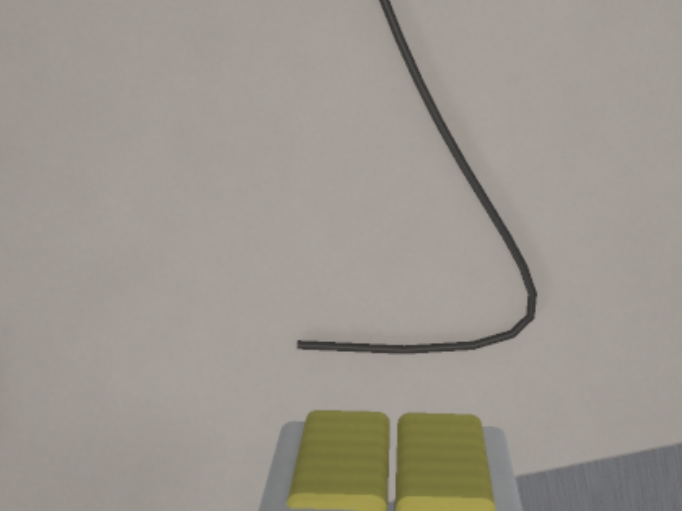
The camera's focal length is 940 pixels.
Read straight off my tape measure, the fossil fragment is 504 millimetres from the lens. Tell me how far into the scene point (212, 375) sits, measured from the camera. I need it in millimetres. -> approx. 370 millimetres
